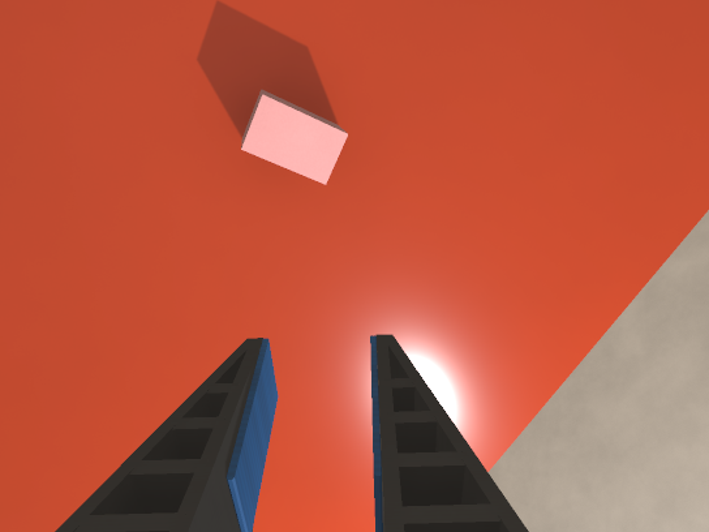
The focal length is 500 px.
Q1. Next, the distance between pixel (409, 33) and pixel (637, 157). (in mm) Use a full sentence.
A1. The 3D distance between pixel (409, 33) and pixel (637, 157) comes to 134 mm.

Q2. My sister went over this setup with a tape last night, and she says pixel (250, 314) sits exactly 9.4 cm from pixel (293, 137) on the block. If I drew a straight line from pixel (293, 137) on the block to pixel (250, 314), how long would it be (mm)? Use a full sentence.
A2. As the crow flies, pixel (293, 137) on the block to pixel (250, 314) is 94 mm.

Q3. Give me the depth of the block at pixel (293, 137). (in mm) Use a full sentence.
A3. The distance from the camera to the block at pixel (293, 137) is 191 mm.

